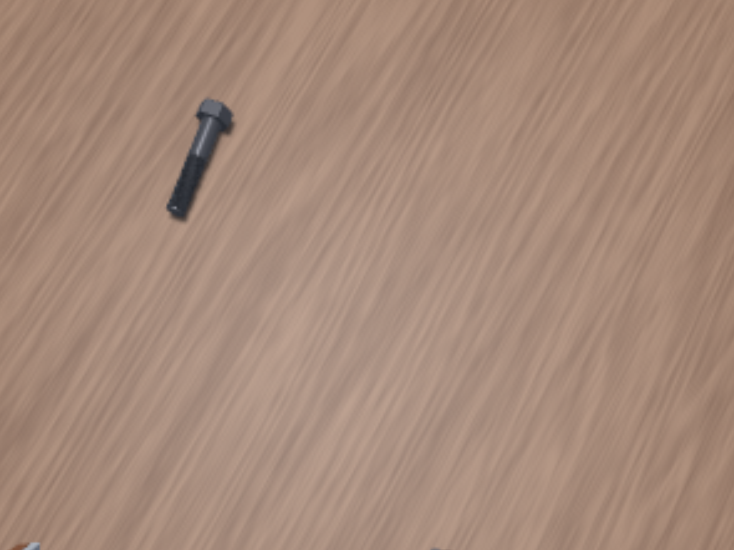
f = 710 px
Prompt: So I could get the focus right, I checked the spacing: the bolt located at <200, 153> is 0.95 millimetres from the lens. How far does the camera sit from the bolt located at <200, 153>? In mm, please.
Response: That 0.95 millimetres doesn't fit this picture. I'd estimate 281 millimetres.

